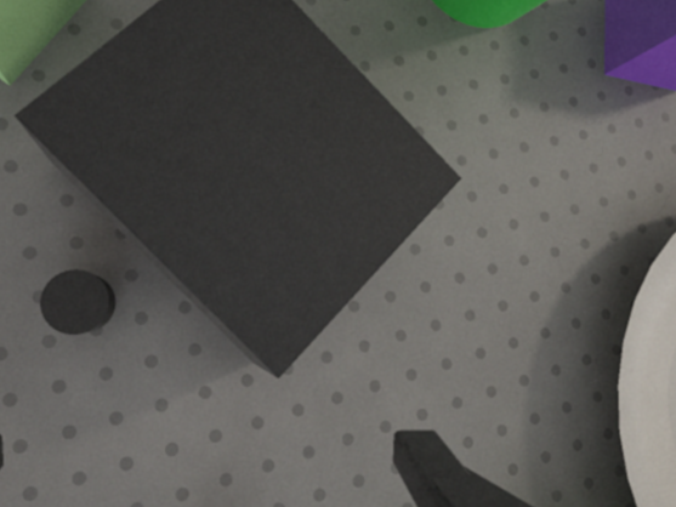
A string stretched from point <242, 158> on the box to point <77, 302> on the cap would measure 7.1 cm.
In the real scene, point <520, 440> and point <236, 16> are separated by 19.8 cm, point to point.
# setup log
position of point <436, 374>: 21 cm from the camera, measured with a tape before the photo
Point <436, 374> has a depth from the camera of 21 cm.
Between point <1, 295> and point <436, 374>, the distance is 16.9 cm.
